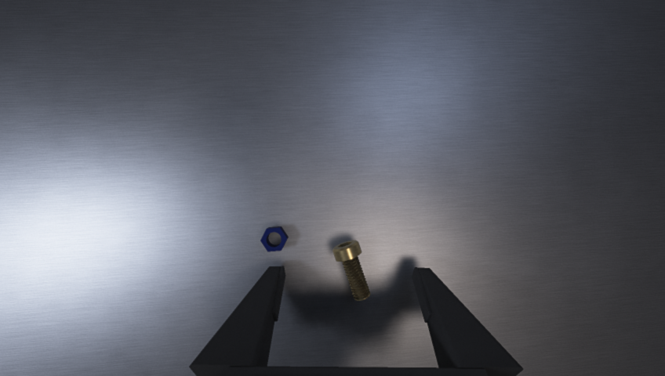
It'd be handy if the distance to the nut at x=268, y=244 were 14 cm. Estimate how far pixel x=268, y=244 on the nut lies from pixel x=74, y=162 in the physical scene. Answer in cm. ~11.8 cm
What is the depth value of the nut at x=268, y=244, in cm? ~14.1 cm
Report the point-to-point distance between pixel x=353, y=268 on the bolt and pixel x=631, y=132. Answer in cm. ~20 cm
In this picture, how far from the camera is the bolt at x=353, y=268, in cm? ~13.6 cm
